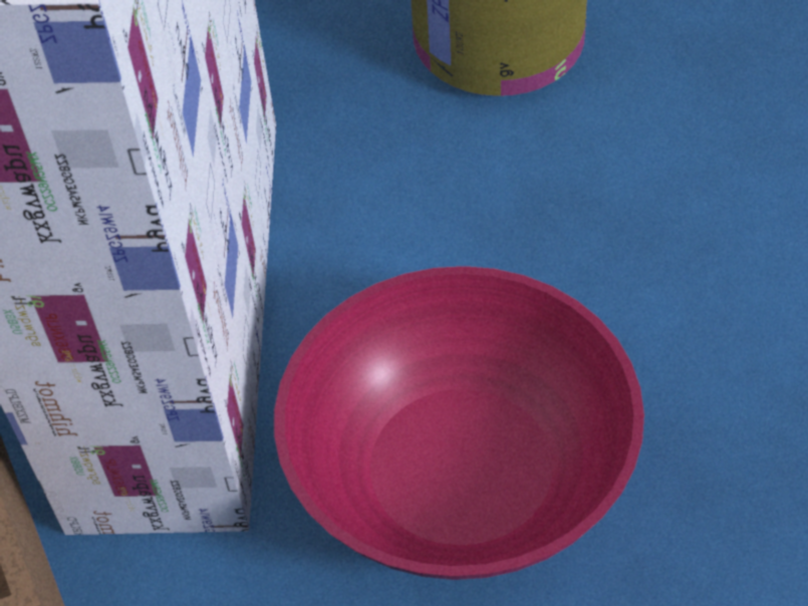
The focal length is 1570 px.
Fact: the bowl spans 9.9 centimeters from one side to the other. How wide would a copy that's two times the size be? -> 19.8 centimeters
